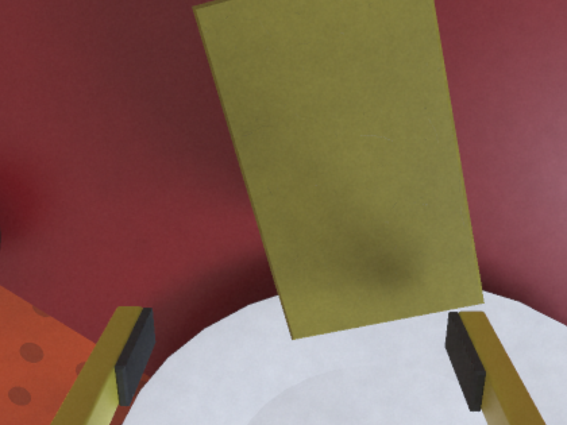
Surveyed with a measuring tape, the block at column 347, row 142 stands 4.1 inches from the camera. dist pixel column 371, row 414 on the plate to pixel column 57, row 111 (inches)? 6 inches.
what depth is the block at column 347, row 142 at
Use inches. 4.1 inches.
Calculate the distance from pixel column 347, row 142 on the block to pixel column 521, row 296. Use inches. 4.6 inches.
